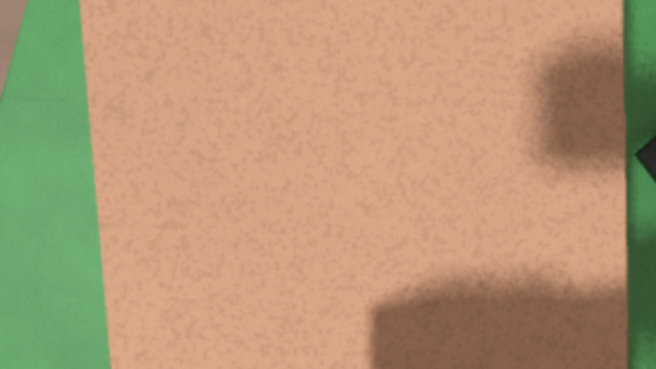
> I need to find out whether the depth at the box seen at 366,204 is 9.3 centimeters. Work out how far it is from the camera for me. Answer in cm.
About 15.8 cm.
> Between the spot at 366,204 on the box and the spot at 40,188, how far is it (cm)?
About 15.8 cm.
